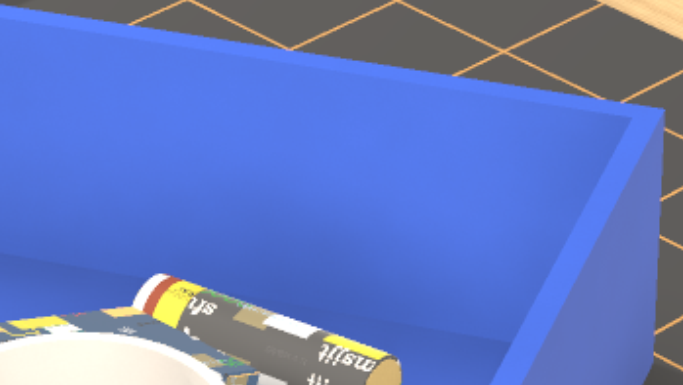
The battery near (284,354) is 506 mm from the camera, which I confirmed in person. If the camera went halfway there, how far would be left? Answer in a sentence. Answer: It works out to 253 mm.
